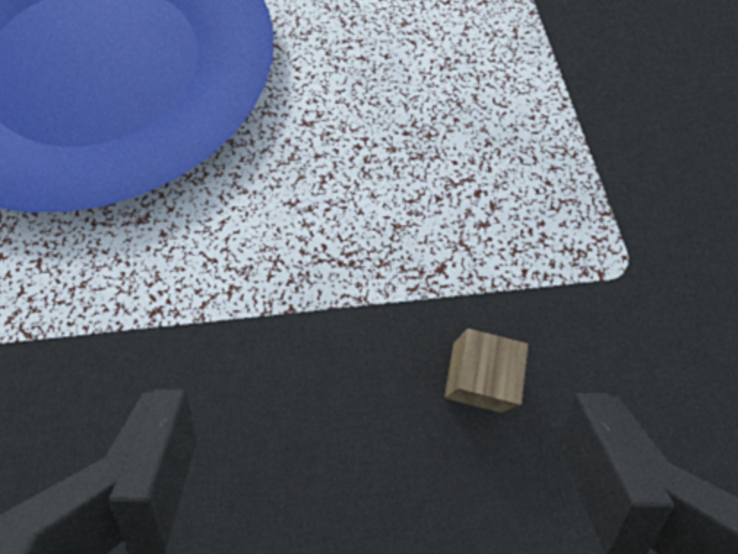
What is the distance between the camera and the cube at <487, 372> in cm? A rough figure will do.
24 cm

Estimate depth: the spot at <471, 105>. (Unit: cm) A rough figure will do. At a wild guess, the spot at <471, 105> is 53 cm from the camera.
34 cm

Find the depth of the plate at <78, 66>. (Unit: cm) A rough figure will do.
32 cm

